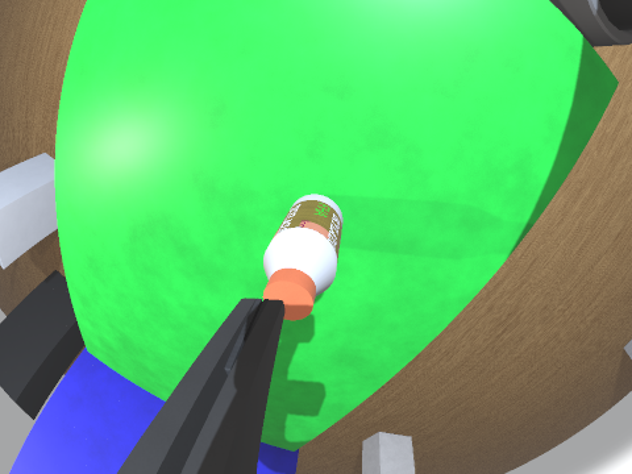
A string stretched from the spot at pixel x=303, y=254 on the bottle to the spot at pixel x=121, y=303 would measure 15.1 in.
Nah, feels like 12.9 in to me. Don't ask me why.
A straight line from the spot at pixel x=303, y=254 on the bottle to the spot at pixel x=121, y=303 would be 15.1 in long.
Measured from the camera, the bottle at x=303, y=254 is 6.7 in away.
